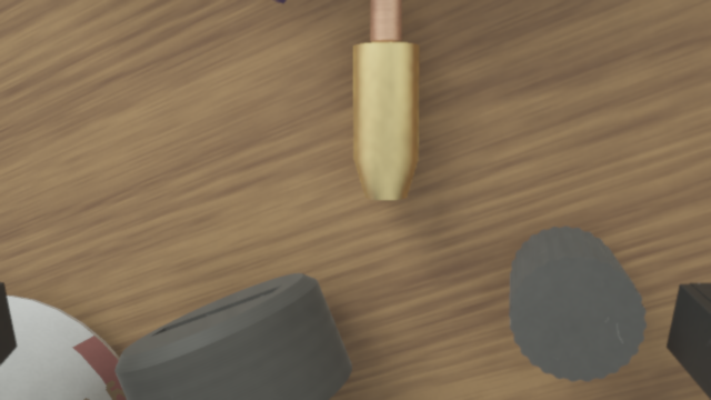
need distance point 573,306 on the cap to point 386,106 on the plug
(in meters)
0.044

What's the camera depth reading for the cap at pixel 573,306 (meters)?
0.092

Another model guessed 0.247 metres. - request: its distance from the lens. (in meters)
0.092

